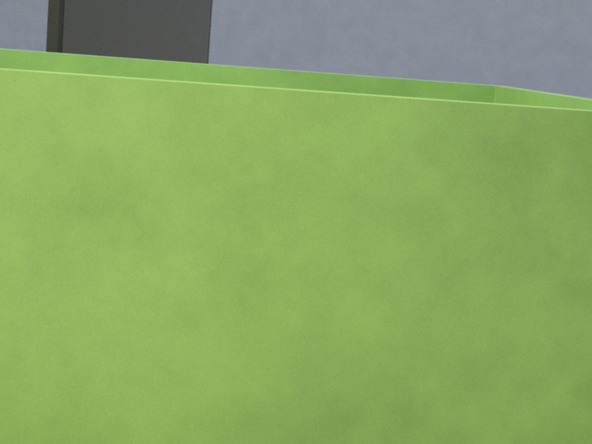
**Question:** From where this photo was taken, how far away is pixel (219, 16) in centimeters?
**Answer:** 452.4 centimetres

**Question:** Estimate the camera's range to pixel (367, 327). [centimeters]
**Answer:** 52.9 centimetres

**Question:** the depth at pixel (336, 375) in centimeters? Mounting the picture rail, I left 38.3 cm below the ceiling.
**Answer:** 53 centimetres

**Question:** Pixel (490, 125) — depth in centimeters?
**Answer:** 52.5 centimetres

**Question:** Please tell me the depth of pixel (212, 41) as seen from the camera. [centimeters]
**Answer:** 454.5 centimetres

